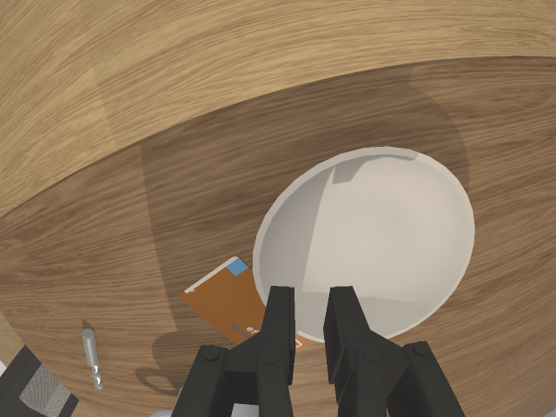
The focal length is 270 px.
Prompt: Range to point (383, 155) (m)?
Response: 0.099 m

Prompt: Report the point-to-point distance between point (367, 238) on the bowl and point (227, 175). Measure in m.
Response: 0.077 m

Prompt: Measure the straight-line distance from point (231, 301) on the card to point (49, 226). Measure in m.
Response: 0.143 m

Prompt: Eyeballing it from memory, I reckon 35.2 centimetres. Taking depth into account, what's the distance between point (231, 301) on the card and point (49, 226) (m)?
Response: 0.143 m

